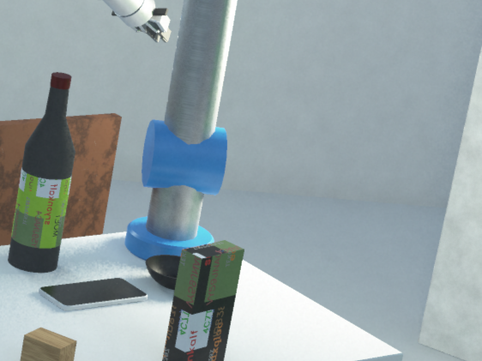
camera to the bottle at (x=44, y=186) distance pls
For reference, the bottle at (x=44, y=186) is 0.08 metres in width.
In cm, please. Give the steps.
Actual size ≈ 8.0 cm (from the question)
Opposite edges: (21, 168), (71, 176)
Apparent size = √((71 − 21)² + (176 − 168)²) = 51 px
Focal length ≈ 2200 px
Distance from the camera = focal length × actual size ÷ apparent size = 2200 × 8.0 ÷ 51 = 345.1 cm
